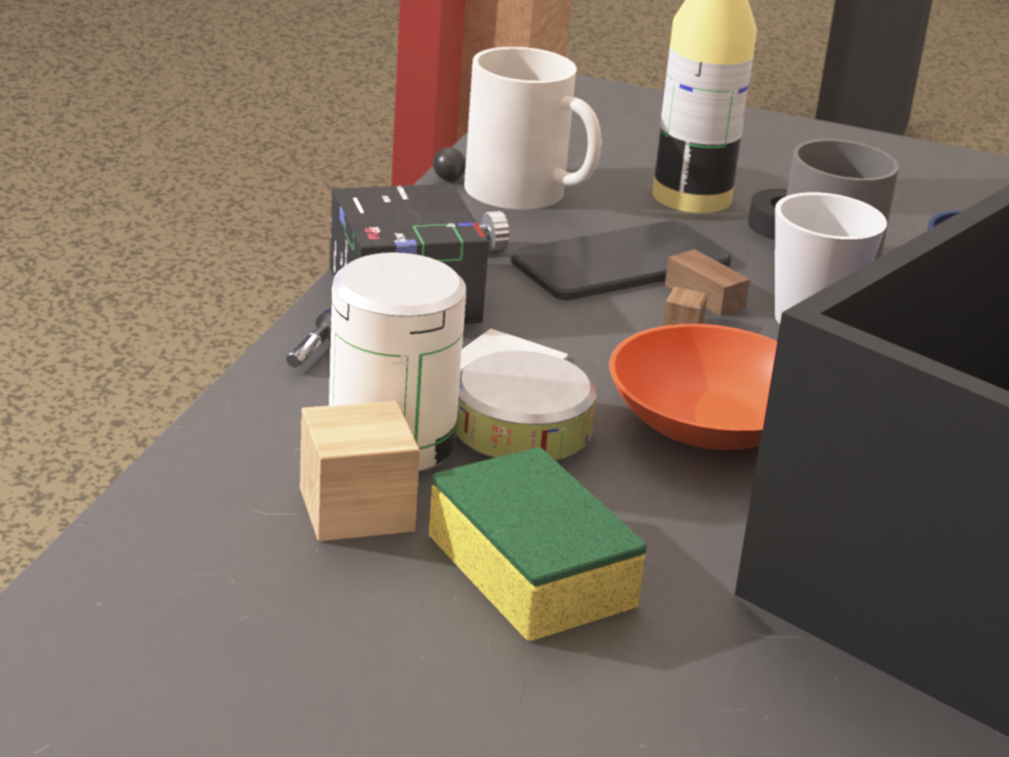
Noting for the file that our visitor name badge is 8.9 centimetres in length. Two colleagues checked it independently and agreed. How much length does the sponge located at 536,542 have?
~11.4 centimetres
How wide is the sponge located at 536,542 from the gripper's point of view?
~7.9 centimetres
